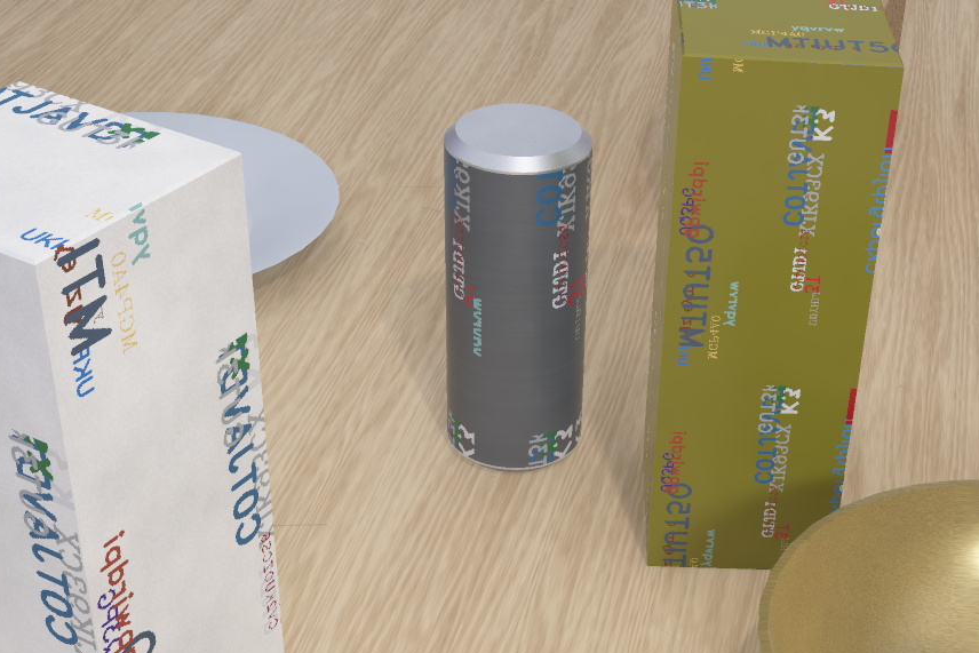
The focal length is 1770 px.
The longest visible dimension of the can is 13.9 cm.
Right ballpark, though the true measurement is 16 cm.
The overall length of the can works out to 16 cm.
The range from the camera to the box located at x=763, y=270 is 66.5 cm.
